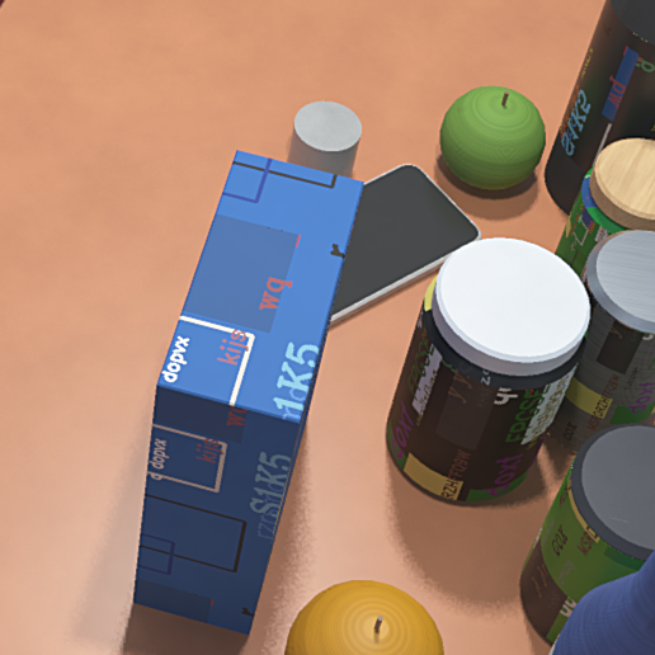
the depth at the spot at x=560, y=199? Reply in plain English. Somewhere near 40.3 inches.
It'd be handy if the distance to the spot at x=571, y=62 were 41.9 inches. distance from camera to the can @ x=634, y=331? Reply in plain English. Maybe 32.6 inches.
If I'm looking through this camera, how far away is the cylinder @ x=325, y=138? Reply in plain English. Maybe 38.9 inches.
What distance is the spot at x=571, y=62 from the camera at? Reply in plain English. About 43.5 inches from the camera.
